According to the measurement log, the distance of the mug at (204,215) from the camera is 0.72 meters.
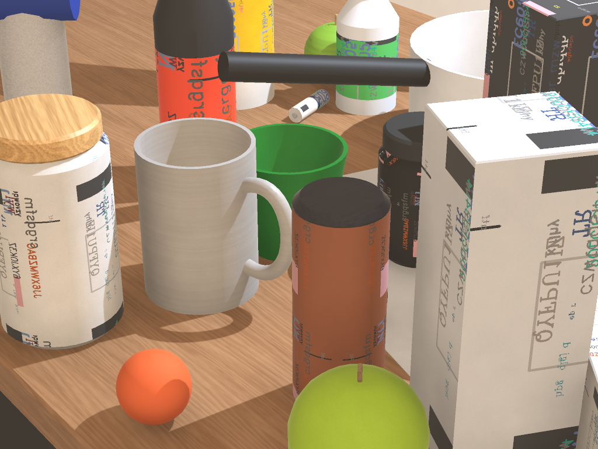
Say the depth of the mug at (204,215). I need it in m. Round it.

0.72 meters

